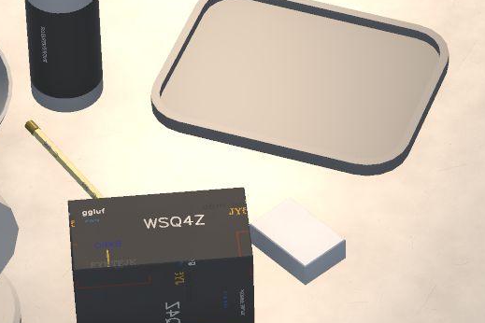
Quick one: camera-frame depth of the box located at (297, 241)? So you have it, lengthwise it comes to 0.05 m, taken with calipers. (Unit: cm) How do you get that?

True size = 5.0 cm, as given
Edges: (264, 215), (331, 267)
Size in the image = sqrt((331 - 264)^2 + (267 - 215)^2) = 85 px
Focal length ≈ 4400 px
Distance = focal length * true size / size in the image = 4400 * 5.0 / 85 = 258.8 cm
